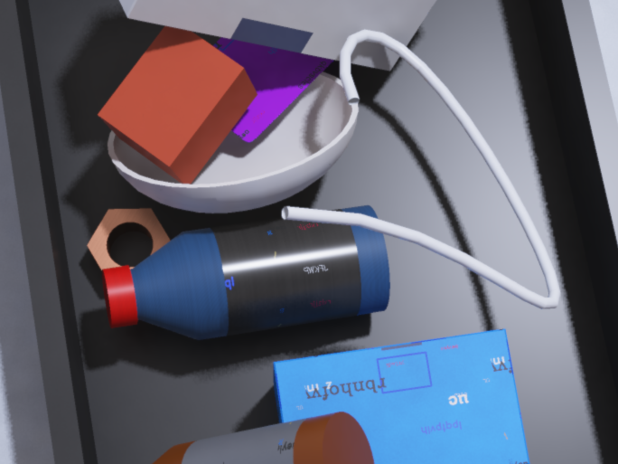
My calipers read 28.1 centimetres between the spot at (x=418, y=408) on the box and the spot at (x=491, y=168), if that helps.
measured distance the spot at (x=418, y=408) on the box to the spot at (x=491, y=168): 28.1 centimetres
